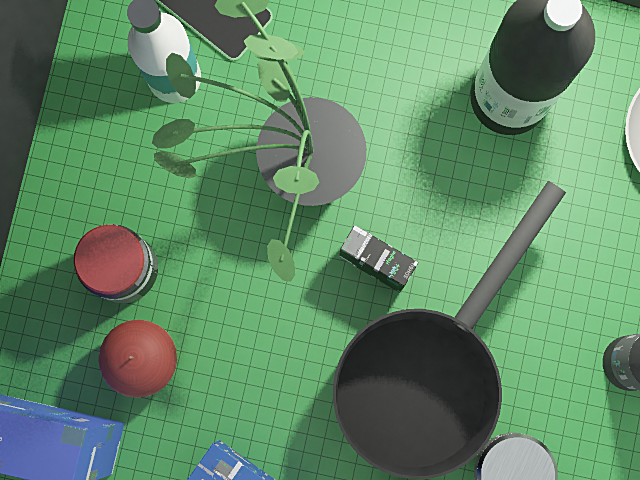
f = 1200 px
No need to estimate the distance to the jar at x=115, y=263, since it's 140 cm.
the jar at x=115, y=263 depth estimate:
140 cm
